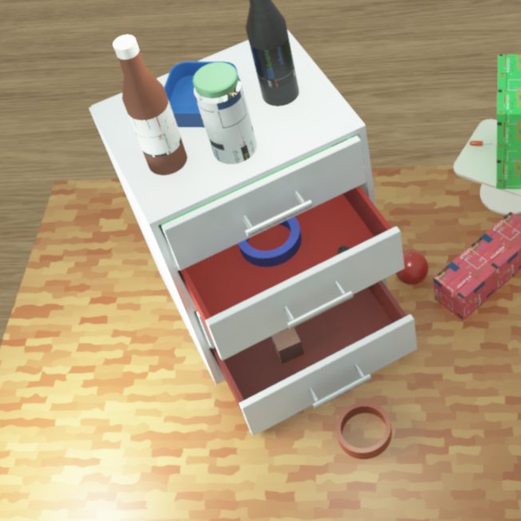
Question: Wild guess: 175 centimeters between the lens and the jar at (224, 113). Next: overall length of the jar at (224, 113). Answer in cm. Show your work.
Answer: Depth ~ 135.7 cm
Opposite edges: (210, 63), (240, 162)
Apparent size = sqrt((240 - 210)**2 + (162 - 63)**2) = 103 px
Focal length ~ 950 px
Actual size = depth * apparent size / focal length = 135.7 * 103 / 950 = 14.7 cm
